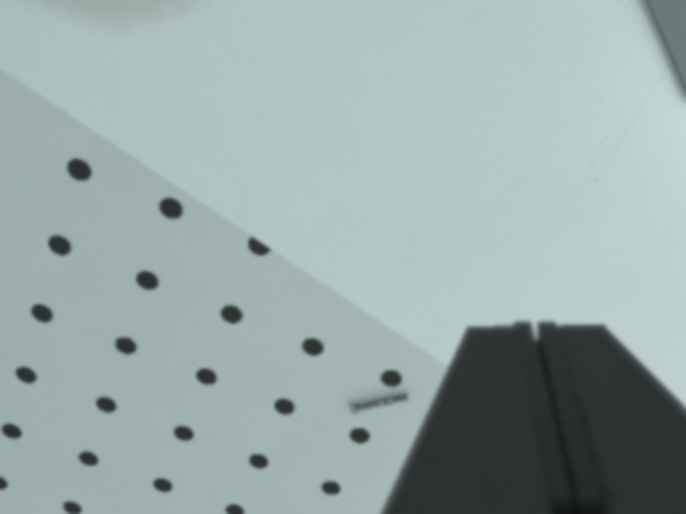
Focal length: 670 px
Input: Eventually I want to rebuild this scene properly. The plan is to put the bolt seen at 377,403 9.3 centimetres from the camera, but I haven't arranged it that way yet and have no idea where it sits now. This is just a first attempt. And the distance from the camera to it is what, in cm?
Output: 28.6cm
